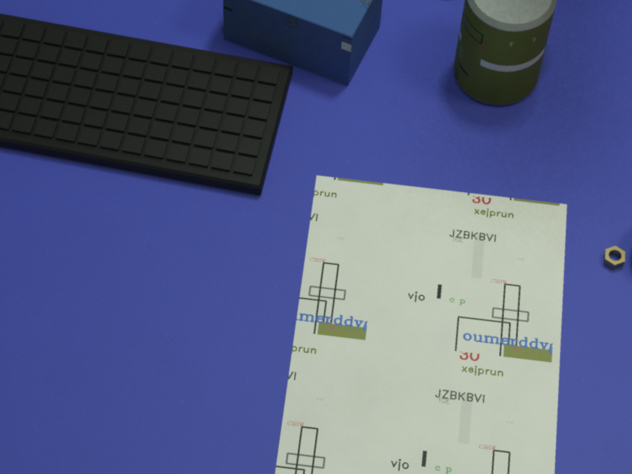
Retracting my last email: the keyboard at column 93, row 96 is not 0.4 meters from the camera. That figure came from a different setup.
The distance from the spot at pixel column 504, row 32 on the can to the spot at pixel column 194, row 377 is 0.4 meters.
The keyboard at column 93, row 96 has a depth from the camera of 1.4 meters.
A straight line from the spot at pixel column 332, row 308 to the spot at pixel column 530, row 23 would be 0.3 meters long.
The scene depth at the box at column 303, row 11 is 1.4 meters.
